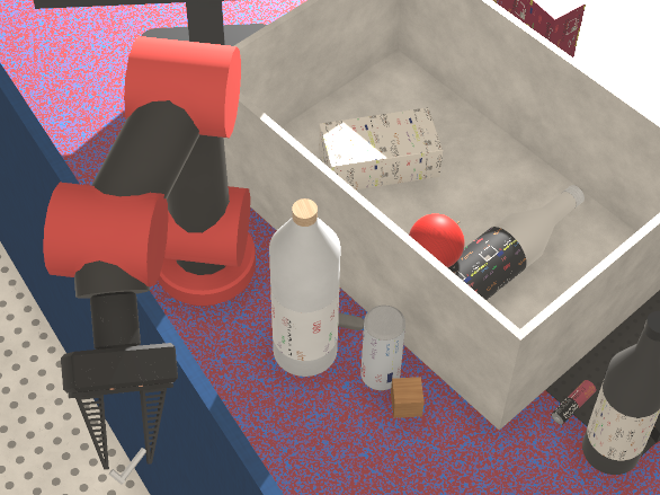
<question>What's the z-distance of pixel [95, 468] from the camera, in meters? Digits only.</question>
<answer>2.42</answer>
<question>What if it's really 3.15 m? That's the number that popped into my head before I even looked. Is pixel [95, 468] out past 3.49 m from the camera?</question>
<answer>No.</answer>
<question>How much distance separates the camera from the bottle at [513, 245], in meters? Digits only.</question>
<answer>1.83</answer>
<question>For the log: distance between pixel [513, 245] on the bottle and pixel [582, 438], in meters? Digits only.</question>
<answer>0.28</answer>
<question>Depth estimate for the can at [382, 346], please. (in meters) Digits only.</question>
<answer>1.69</answer>
